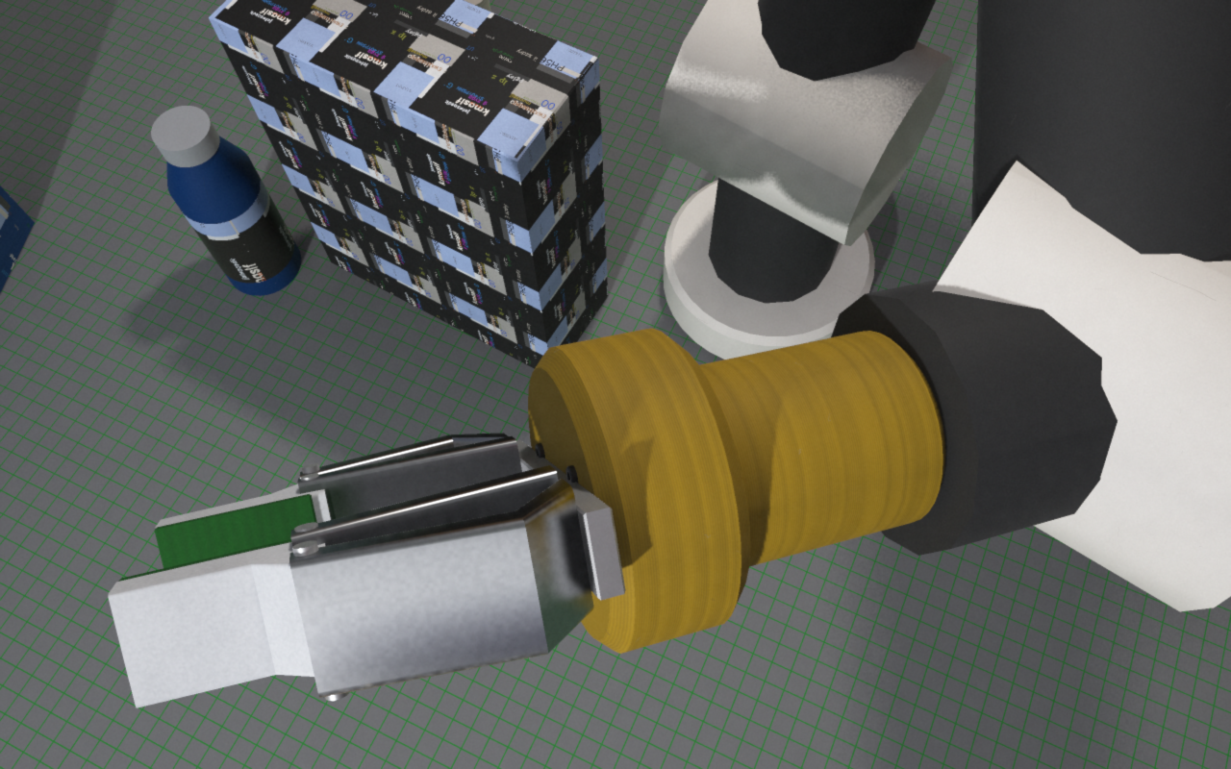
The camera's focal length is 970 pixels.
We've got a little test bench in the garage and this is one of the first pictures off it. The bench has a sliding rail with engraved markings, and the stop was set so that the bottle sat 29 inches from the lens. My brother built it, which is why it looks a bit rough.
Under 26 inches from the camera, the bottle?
No
